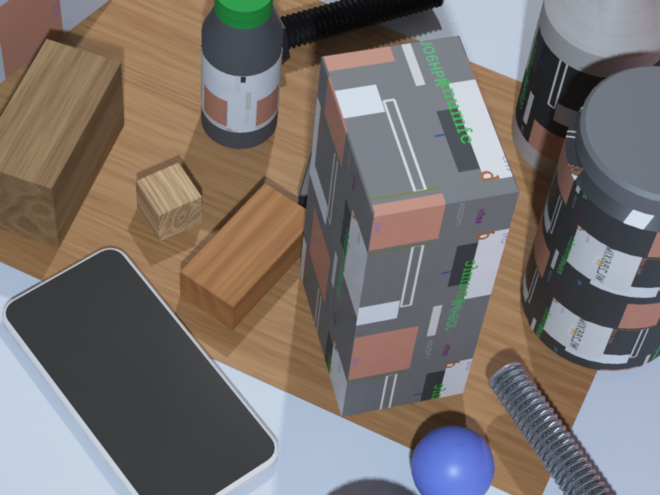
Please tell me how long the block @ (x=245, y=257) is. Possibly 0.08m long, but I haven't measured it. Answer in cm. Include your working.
Depth ≈ 85.5 cm
Endpoints: (199, 308), (295, 203)
Apparent span = √((295 − 199)² + (308 − 203)²) = 142 px
Focal length ≈ 1650 px
Physical span = depth × apparent span ÷ focal length = 85.5 × 142 ÷ 1650 = 7.4 cm
